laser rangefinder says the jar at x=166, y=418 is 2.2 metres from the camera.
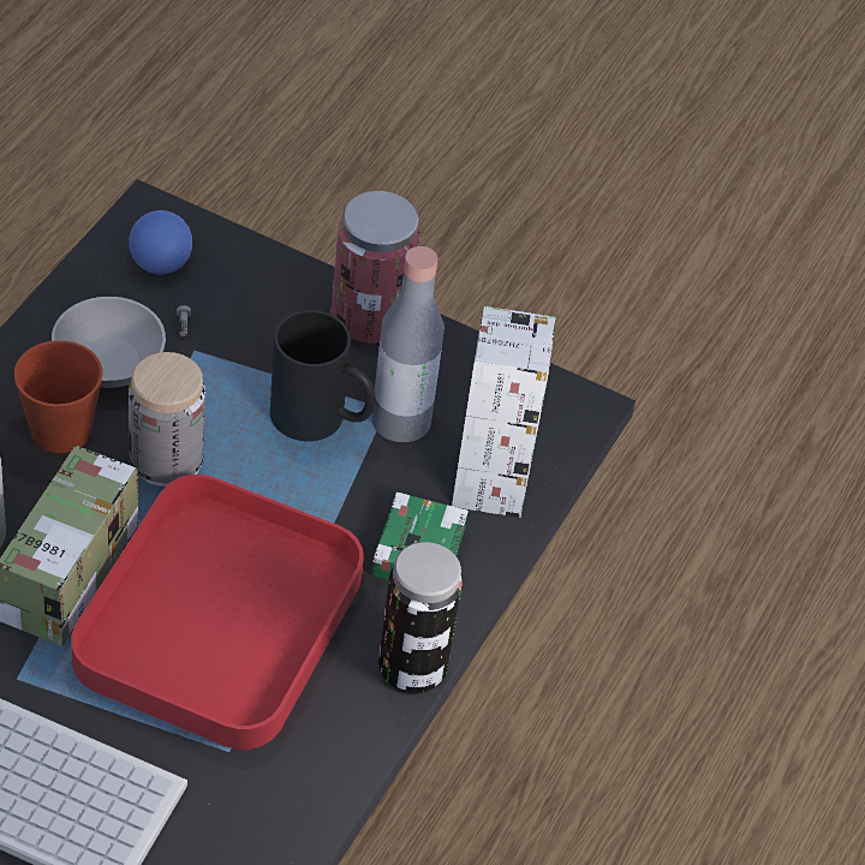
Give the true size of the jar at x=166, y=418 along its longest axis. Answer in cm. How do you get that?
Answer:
Depth = 220.0 cm (from the question)
Opposite edges: (166, 352), (166, 484)
Span in the image = 484 - 352 = 132 px
Focal length ≈ 2370 px
Actual span = depth · span in the image / focal length = 220.0 · 132 / 2370 = 12.3 cm
